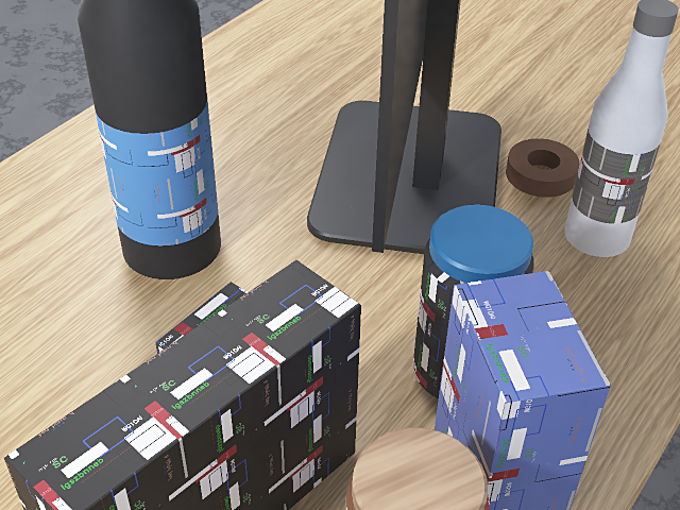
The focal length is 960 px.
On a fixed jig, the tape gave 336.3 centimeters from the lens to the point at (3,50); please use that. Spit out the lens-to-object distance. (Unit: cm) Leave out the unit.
336.3
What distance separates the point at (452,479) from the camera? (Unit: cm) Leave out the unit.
72.4
